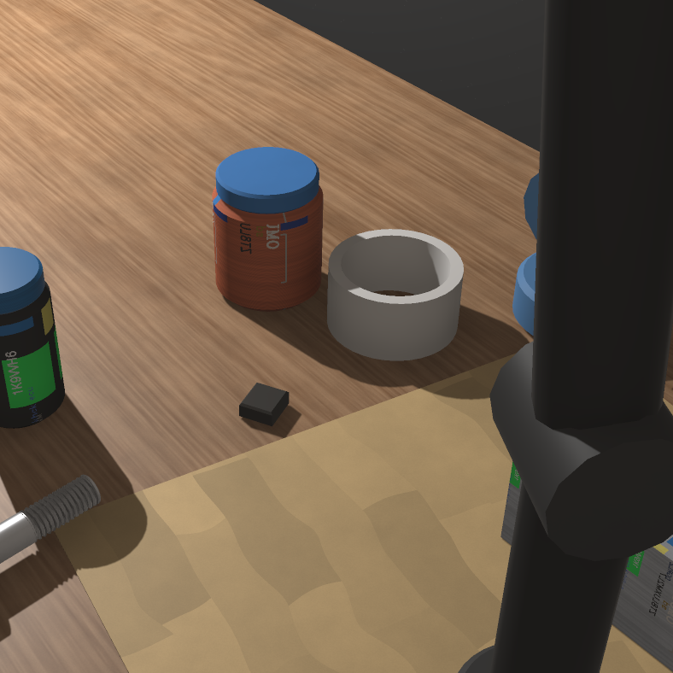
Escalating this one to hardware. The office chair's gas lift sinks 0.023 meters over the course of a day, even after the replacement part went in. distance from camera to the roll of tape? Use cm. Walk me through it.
Actual size: about 8.9 cm
Edge pixels: (328, 290), (459, 299)
Size in the image = sqrt((459 - 328)^2 + (299 - 290)^2) = 131 px
Focal length: about 1170 px
Depth = focal length * actual size / size in the image = 1170 * 8.9 / 131 = 79.5 cm
